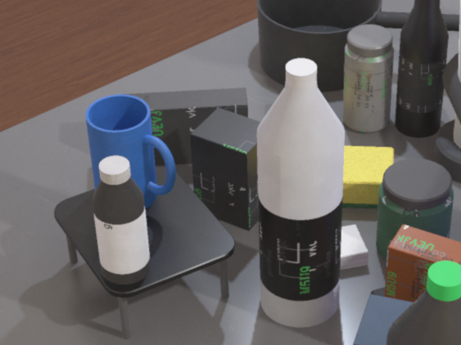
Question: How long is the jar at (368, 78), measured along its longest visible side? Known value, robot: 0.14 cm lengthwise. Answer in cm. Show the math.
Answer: 0.14 cm can't be right, so I'll go by the picture.
Depth ≈ 164.3 cm
Opposite edges: (366, 132), (370, 25)
Size in pixels = √((370 - 366)² + (132 - 25)²) = 107 px
Focal length ≈ 1290 px
Actual size = depth × size in pixels / focal length = 164.3 × 107 / 1290 = 13.6 cm
